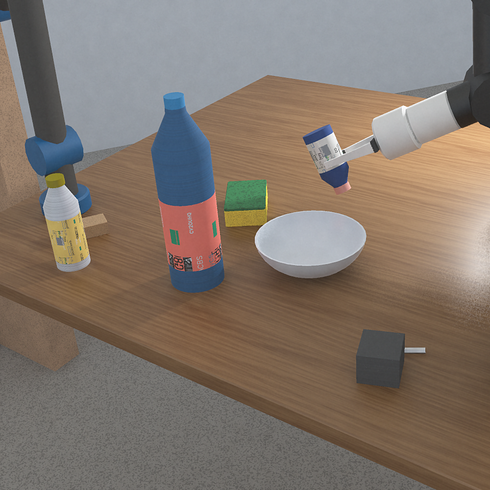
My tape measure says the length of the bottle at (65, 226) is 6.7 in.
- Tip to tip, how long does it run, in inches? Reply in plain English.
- It's 6.7 in long.
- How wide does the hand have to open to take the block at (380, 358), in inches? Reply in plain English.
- 2.5 in
